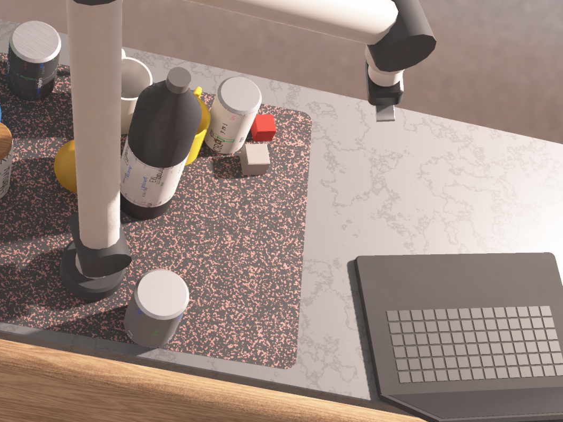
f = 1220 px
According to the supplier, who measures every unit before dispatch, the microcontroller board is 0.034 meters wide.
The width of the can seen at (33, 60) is 0.07 meters.
